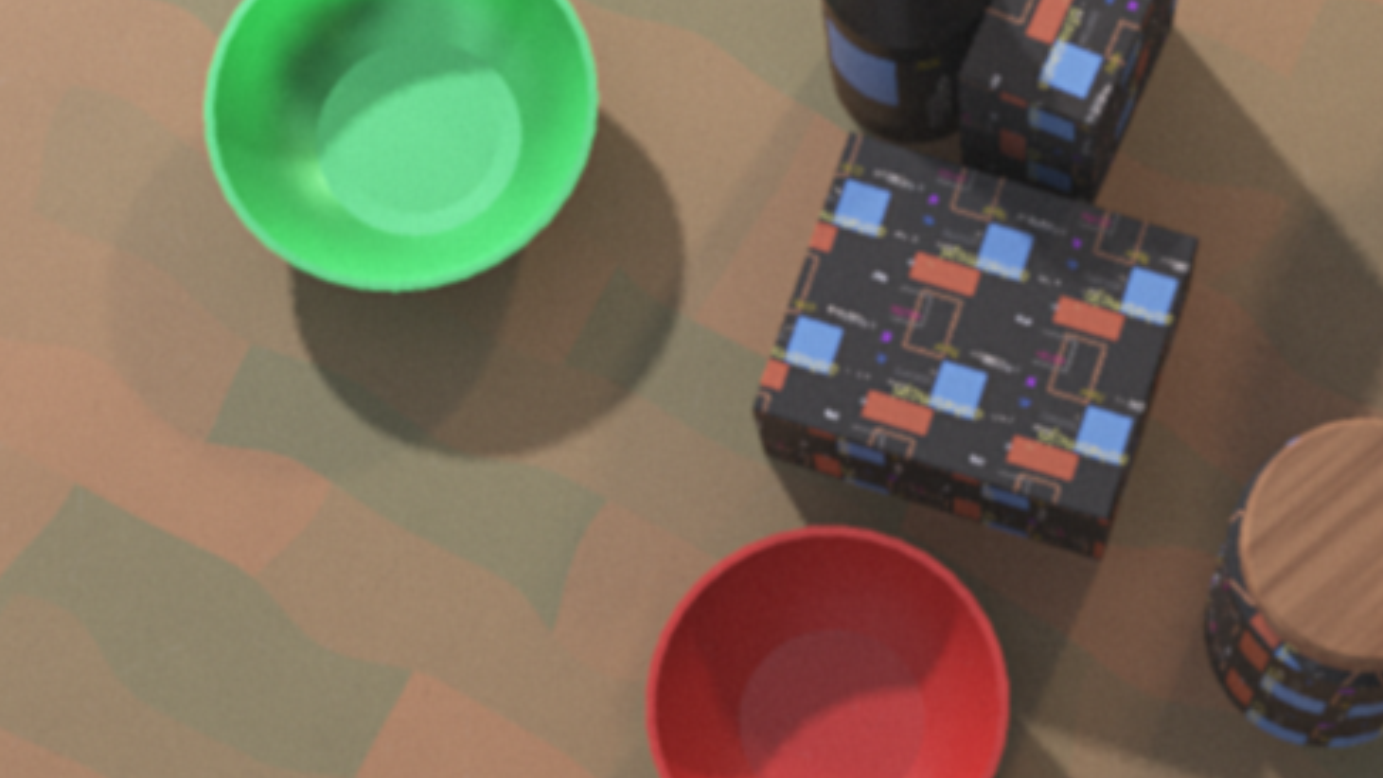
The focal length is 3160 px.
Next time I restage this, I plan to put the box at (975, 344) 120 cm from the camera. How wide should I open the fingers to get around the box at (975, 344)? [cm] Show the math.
Depth ≈ 104.8 cm
Edges: (796, 288), (1151, 399)
Size in pixels = √((1151 − 796)² + (399 − 288)²) = 372 px
True size = depth × size in pixels / focal length = 104.8 × 372 / 3160 = 12.3 cm
